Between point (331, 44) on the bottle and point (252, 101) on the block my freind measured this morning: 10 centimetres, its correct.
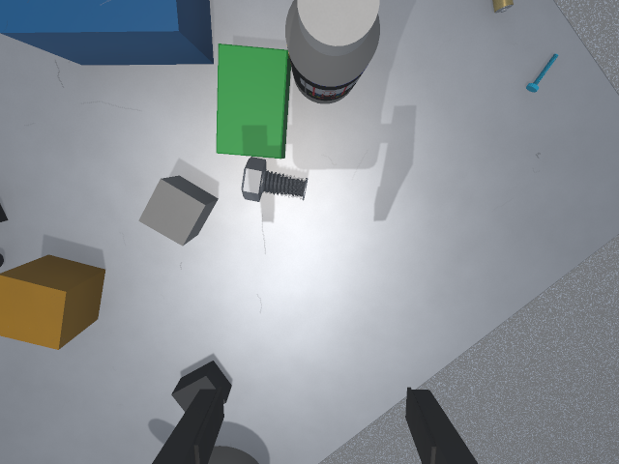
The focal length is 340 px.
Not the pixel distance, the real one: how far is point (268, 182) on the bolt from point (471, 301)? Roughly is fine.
about 23 centimetres
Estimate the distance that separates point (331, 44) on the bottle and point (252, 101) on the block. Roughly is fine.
10 centimetres
